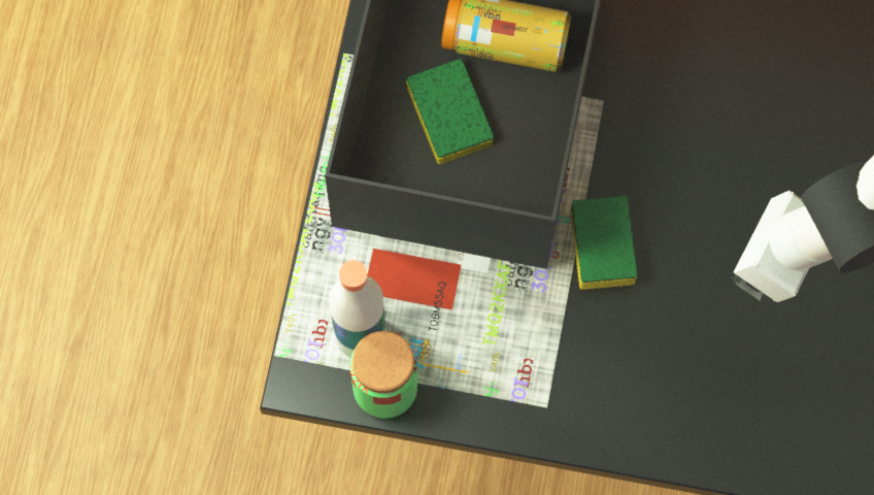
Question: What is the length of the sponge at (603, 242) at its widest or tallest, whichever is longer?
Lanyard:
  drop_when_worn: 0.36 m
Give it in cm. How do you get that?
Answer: Distance ≈ 243.6 cm
Endpoints: (598, 198), (609, 286)
Size in pixels = √((609 − 598)² + (286 − 198)²) = 89 px
Focal length ≈ 2090 px
Actual size = distance × size in pixels / focal length = 243.6 × 89 / 2090 = 10.4 cm
